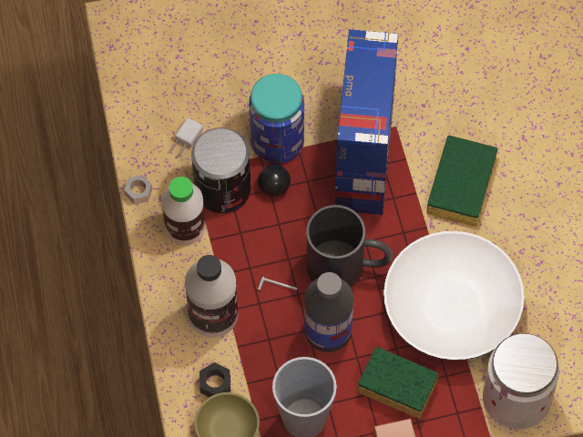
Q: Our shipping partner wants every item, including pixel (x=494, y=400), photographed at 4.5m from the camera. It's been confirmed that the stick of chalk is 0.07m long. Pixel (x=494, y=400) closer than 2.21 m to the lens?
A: No.
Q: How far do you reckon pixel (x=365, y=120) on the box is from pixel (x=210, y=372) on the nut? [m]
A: 0.38
